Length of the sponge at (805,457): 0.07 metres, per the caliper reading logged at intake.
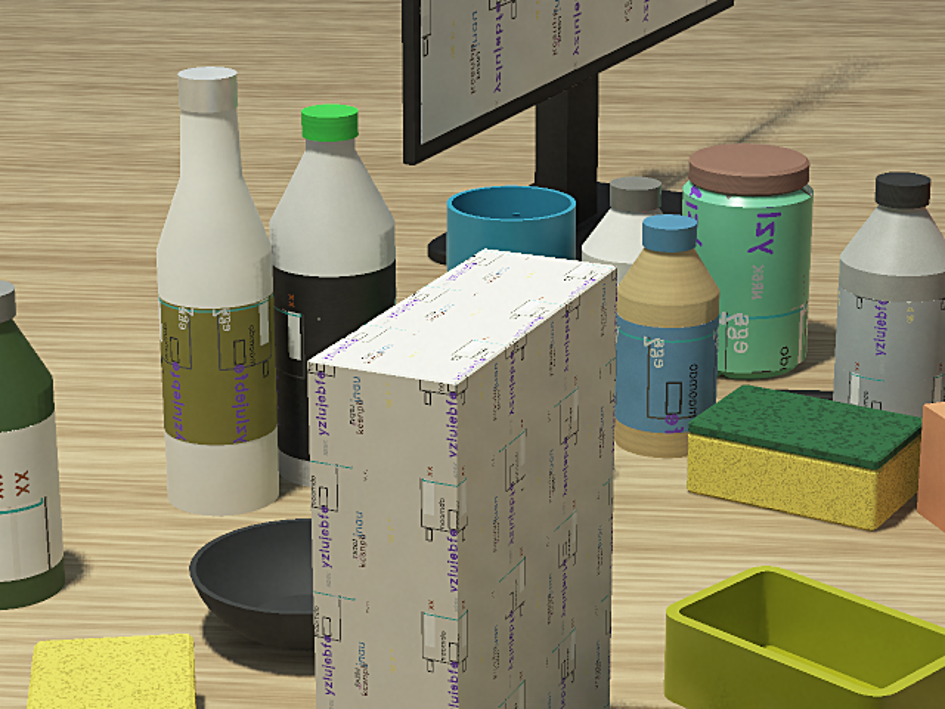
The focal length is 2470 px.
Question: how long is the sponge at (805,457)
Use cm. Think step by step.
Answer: Actual size ~ 7.0 cm (your figure)
Answer: 7.0 cm
